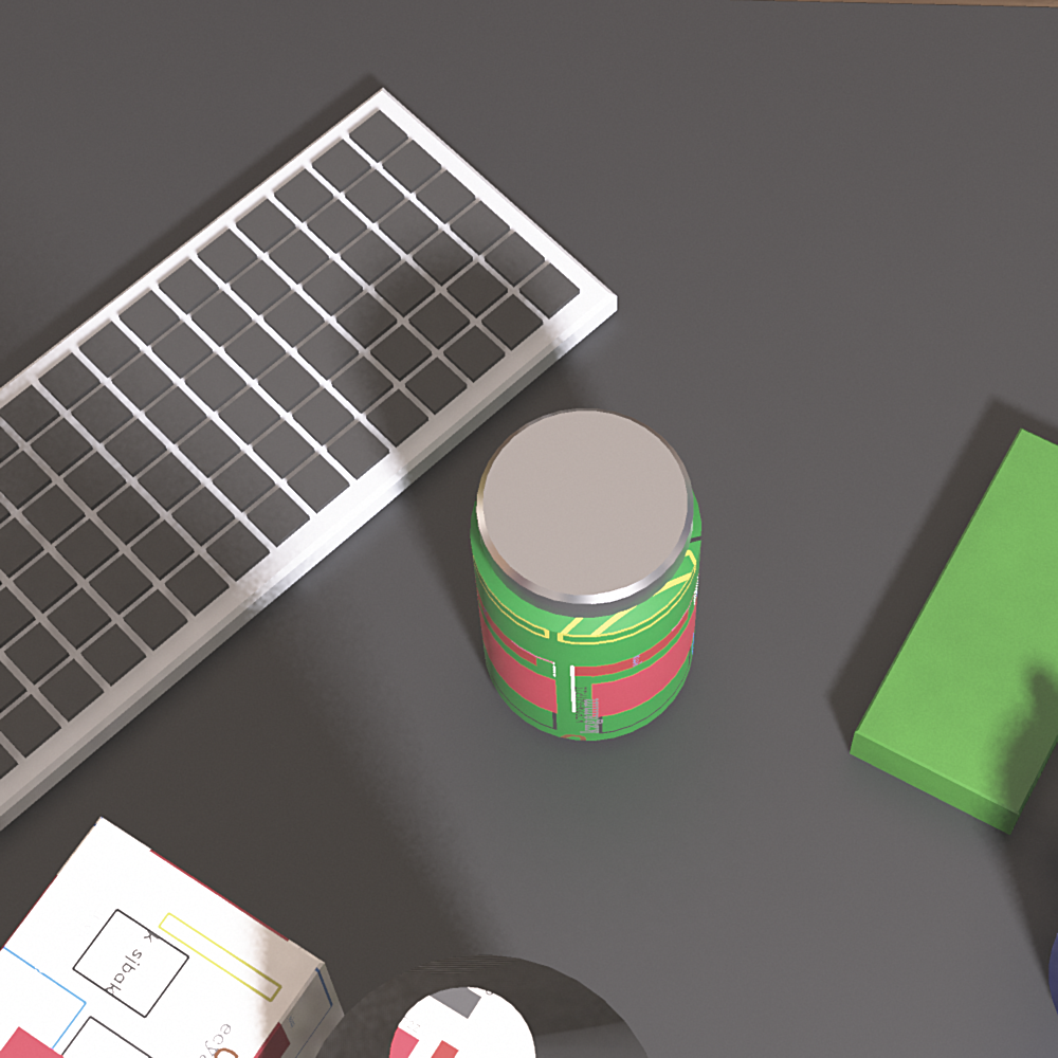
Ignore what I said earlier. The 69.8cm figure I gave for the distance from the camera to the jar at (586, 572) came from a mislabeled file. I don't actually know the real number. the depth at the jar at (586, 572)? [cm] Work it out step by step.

Actual span ≈ 7.0 cm
Edge pixels: (475, 574), (697, 574)
Span in pixels = 697 - 475 = 222 px
Focal length ≈ 2570 px
Distance from the camera = focal length × actual span / span in pixels = 2570 × 7.0 / 222 = 81.0 cm
